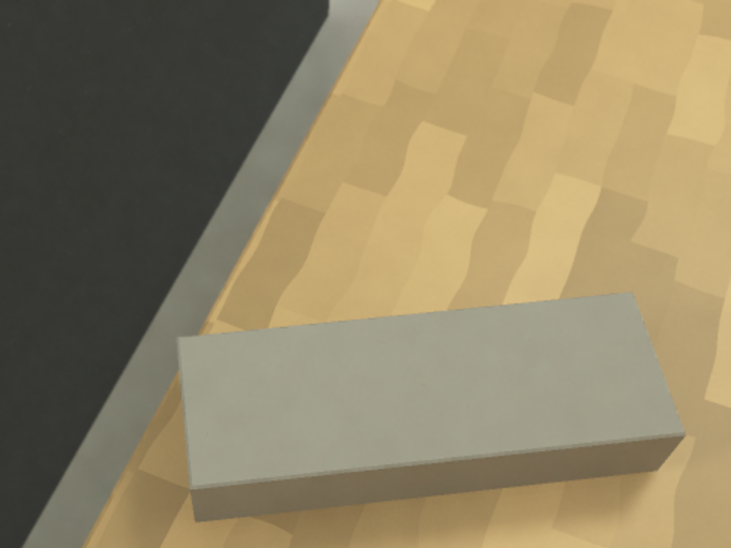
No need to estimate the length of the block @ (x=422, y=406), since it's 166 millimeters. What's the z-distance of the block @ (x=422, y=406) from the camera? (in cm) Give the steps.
Real size = 16.6 cm (given)
Endpoints: (185, 430), (664, 376)
Apparent size = sqrt((664 - 185)**2 + (430 - 376)**2) = 482 px
Focal length ~ 1020 px
Distance = focal length * real size / apparent size = 1020 * 16.6 / 482 = 35.1 cm
